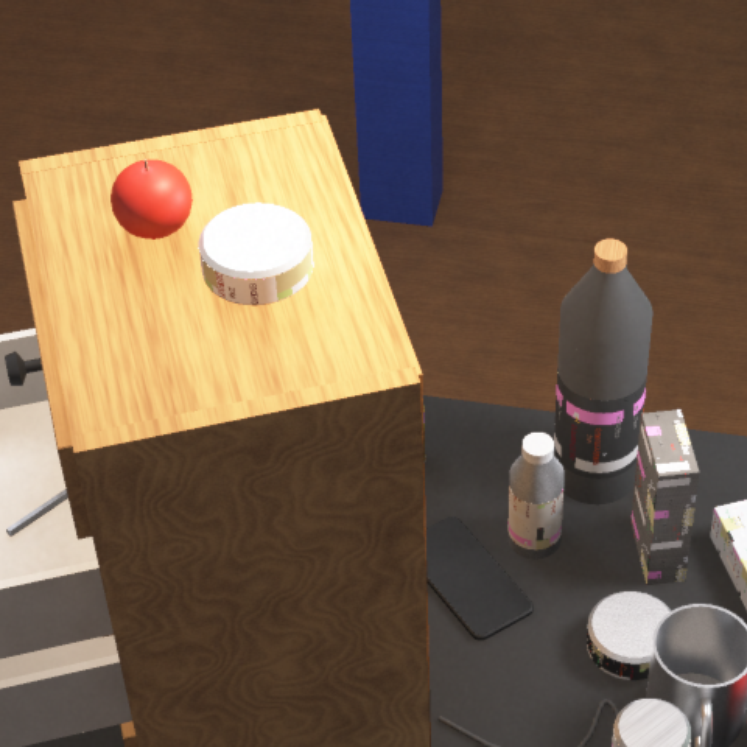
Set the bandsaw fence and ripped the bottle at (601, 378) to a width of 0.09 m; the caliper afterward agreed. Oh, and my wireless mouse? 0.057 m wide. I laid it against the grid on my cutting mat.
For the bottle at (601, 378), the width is 0.09 m.
